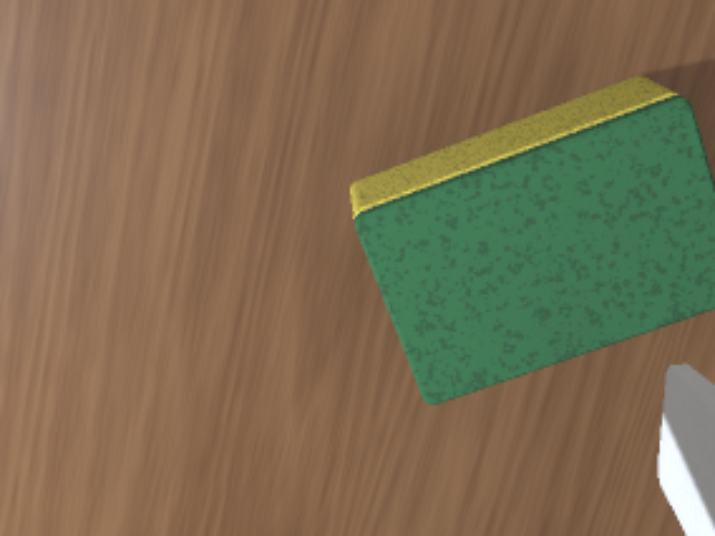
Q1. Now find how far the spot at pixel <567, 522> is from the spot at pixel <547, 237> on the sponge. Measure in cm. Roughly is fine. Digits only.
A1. 12

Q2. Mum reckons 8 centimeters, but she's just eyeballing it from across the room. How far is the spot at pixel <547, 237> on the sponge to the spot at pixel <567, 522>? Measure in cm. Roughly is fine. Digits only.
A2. 12

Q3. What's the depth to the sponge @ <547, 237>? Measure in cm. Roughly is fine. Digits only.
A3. 27

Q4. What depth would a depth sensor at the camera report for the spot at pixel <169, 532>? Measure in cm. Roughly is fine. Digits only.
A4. 34

